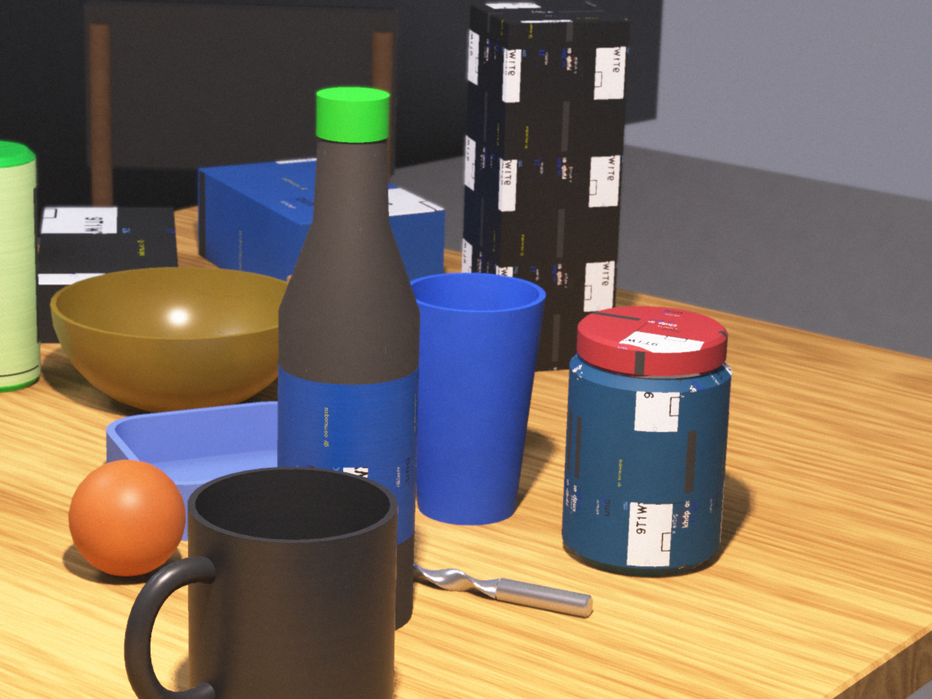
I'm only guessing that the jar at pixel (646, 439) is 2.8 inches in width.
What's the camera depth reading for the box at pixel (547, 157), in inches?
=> About 51.9 inches.
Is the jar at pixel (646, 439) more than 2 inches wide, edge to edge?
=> Yes.
